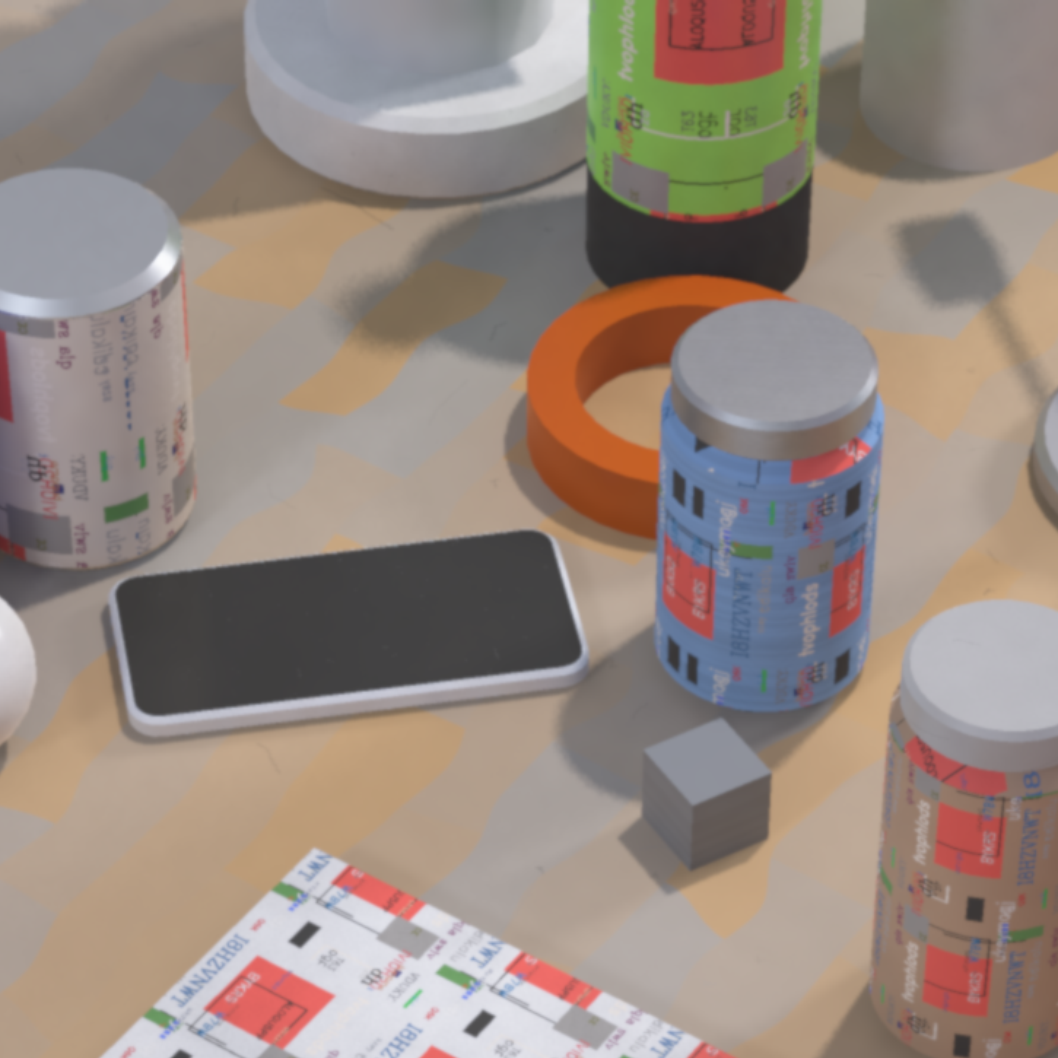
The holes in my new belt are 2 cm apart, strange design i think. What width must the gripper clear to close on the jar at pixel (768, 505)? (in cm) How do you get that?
Depth ≈ 141.7 cm
Edge pixels: (658, 503), (877, 509)
Size in pixels = √((877 − 658)² + (509 − 503)²) = 219 px
Focal length ≈ 4770 px
Real size = depth × size in pixels ÷ focal length = 141.7 × 219 ÷ 4770 = 6.5 cm
